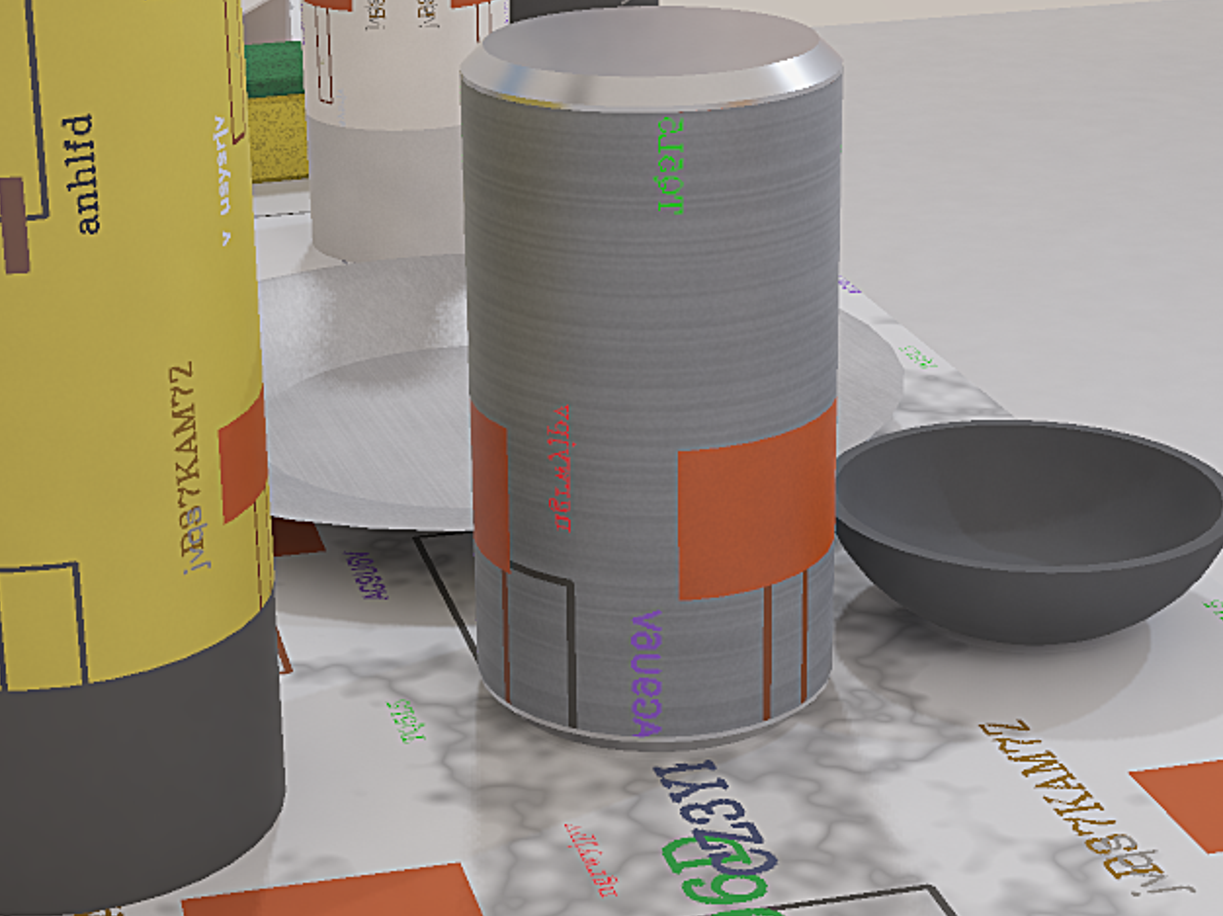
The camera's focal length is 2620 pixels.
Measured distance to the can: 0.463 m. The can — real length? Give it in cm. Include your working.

Distance ≈ 46.3 cm (as stated)
Endpoints: (651, 6), (651, 750)
Apparent size = 750 − 6 = 744 px
Physical size = distance × apparent size / focal length = 46.3 × 744 / 2620 = 13.1 cm
